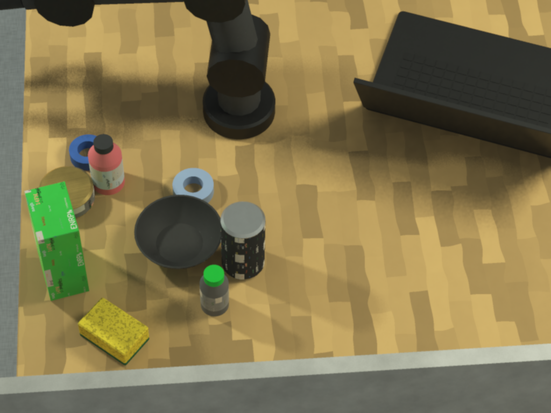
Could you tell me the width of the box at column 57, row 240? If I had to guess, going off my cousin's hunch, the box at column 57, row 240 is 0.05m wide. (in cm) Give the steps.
Distance from the camera ≈ 201.4 cm
Endpoints: (36, 246), (79, 235)
Span in pixels = √((79 − 36)² + (246 − 235)²) = 44 px
Focal length ≈ 1420 px
Real span = distance from the camera × span in pixels / focal length = 201.4 × 44 / 1420 = 6.2 cm
